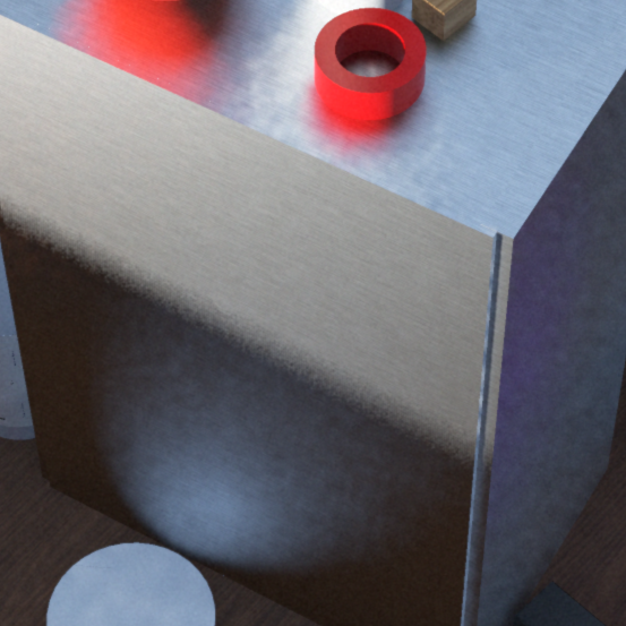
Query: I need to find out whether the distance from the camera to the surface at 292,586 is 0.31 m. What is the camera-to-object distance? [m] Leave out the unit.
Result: 1.52
